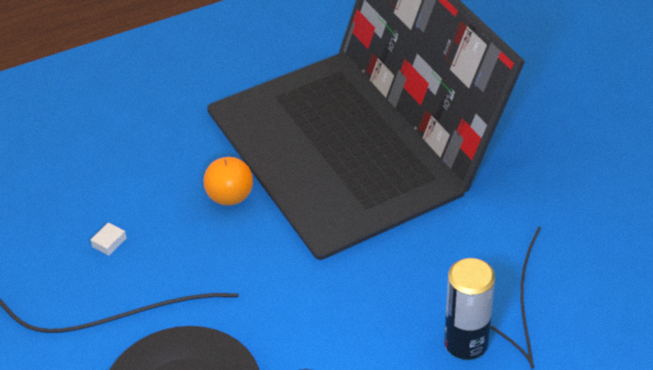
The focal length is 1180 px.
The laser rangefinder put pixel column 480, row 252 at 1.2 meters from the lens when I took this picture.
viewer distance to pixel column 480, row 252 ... 1.2 meters
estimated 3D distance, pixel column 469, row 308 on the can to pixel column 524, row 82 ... 0.4 meters
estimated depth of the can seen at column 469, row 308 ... 1 meter
